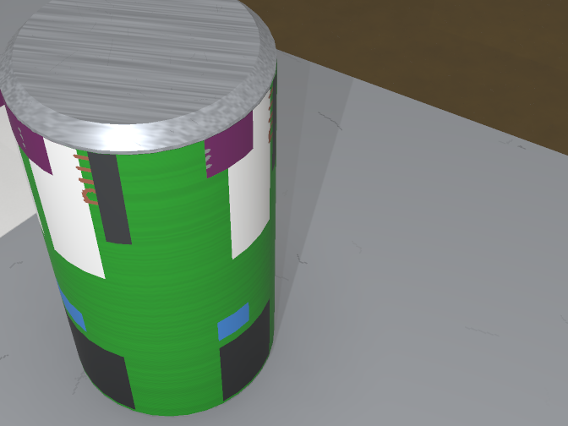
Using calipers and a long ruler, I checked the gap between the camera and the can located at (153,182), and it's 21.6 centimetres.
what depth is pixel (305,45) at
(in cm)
181.7
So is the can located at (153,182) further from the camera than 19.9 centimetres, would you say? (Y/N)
Y.
